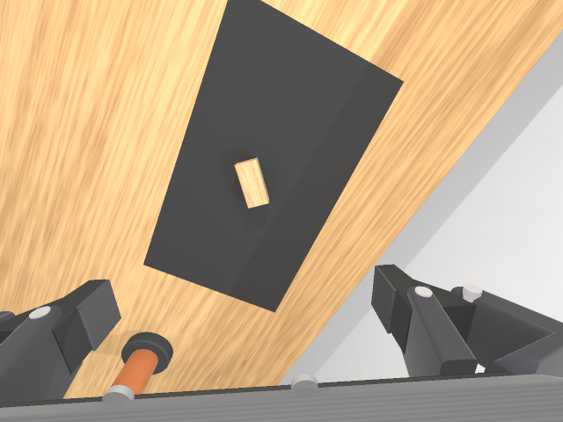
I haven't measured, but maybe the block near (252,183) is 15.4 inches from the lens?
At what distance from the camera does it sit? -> about 13.6 inches
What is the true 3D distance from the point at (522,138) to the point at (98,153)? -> about 34.6 inches
